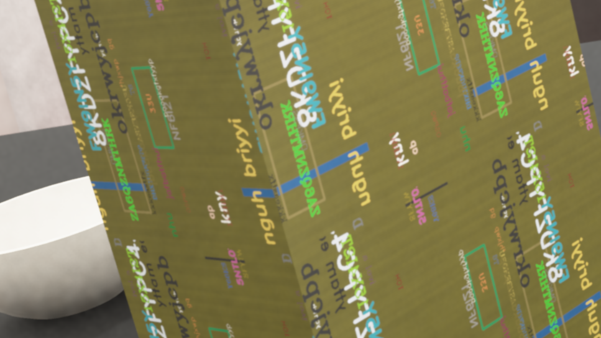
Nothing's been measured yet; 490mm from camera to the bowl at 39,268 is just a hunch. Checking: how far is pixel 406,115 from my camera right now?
320mm
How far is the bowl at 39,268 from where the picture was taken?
559mm
